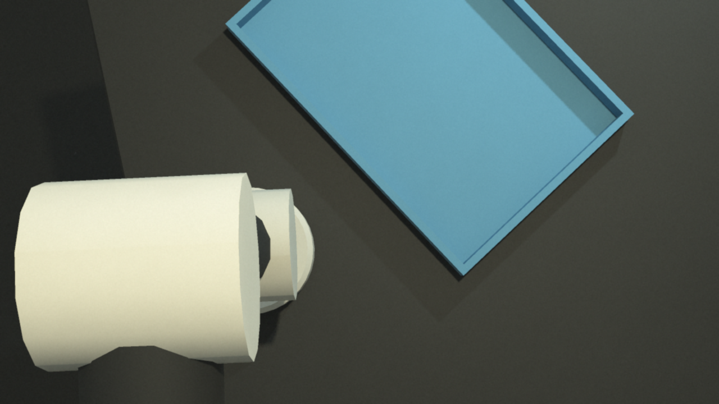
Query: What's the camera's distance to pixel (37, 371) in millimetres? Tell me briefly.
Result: Along the camera's viewing axis, pixel (37, 371) is 1704 mm out.
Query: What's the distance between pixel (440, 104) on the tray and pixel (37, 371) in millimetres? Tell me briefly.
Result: Between pixel (440, 104) on the tray and pixel (37, 371), the distance is 1130 mm.
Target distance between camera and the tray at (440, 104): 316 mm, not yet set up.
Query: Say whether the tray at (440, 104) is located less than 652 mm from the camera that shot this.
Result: no
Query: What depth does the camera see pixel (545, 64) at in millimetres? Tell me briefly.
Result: Relative to the camera, pixel (545, 64) sits at a depth of 828 mm.
